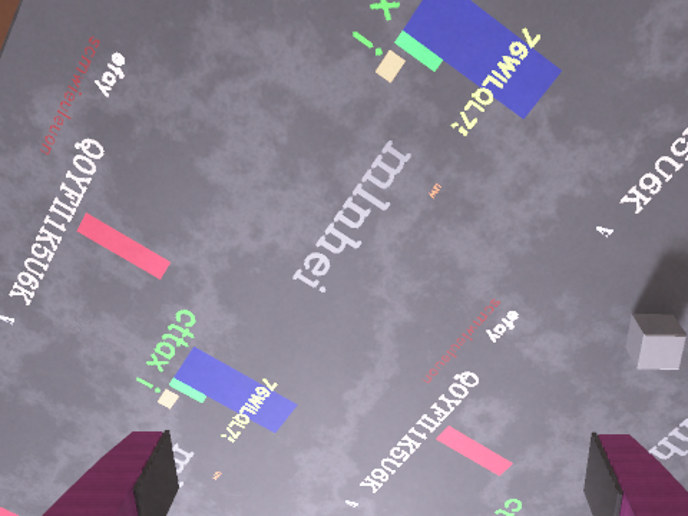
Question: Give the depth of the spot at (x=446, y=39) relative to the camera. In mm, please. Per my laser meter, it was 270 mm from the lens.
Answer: 270 mm.

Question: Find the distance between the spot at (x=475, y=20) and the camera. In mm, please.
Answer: 265 mm.

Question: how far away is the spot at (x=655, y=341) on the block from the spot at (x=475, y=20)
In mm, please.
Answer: 175 mm.

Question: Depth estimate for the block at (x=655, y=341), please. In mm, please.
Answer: 298 mm.

